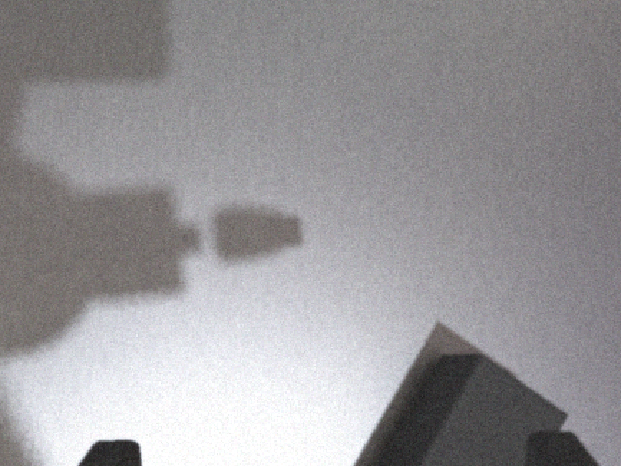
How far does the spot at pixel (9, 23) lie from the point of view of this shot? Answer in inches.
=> 10 in
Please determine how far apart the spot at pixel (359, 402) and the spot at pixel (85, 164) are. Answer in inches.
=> 5.1 in
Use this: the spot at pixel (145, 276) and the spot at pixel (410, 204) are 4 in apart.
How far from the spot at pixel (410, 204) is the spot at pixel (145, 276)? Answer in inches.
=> 4 in
